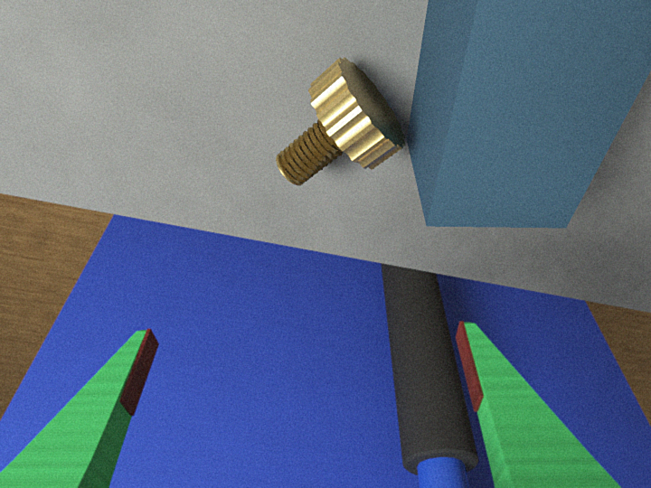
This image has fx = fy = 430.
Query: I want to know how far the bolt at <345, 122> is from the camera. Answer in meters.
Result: ~0.175 m
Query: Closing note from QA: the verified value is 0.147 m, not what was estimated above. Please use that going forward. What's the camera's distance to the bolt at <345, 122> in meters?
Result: 0.147 m
